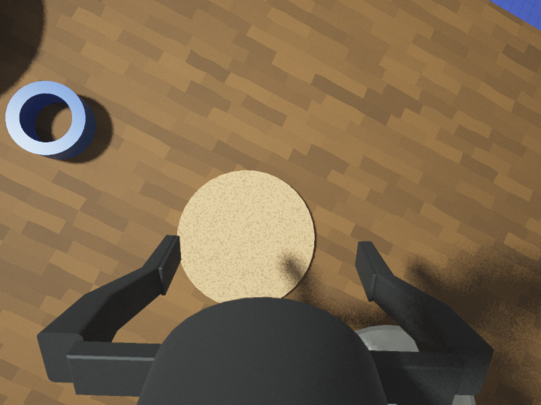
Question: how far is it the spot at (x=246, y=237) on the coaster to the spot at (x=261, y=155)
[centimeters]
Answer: 6.1cm

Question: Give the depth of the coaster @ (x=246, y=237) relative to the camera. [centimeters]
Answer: That's 25.9cm.

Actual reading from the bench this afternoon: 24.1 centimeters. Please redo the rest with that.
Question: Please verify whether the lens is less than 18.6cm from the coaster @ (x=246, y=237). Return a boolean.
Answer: false

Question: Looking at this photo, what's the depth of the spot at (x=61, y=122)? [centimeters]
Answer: 23.4cm.

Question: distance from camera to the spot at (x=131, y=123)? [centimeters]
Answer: 23.9cm.

